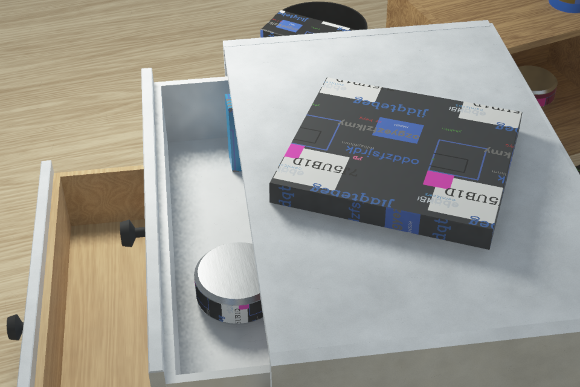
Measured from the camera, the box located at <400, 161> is 87 cm away.
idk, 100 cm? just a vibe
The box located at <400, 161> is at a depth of 87 cm.
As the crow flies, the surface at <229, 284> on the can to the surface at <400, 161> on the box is 20 cm.
